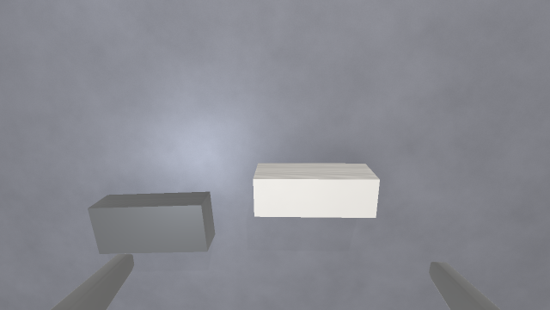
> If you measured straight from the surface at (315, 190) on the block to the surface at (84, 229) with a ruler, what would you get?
267 mm.
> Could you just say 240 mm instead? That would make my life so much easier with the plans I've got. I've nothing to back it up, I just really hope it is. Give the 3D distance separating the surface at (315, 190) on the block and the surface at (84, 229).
267 mm.
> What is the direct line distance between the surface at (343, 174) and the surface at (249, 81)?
123 mm.
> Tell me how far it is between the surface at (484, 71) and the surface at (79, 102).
385 mm.
